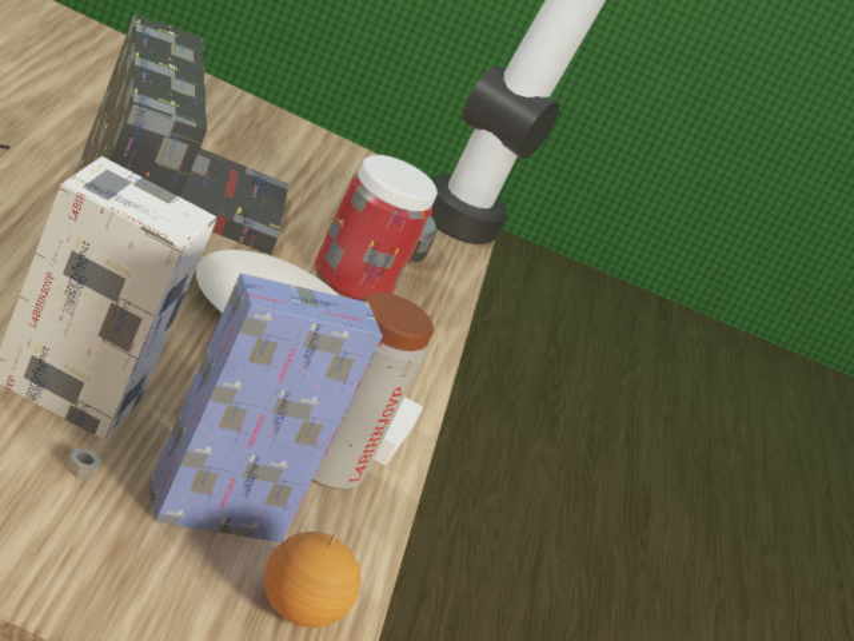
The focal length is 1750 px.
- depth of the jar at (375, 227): 1531 millimeters
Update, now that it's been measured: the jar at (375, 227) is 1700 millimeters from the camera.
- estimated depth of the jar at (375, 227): 1700 millimeters
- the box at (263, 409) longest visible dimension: 205 millimeters
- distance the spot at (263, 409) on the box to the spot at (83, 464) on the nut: 149 millimeters
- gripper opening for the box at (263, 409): 111 millimeters
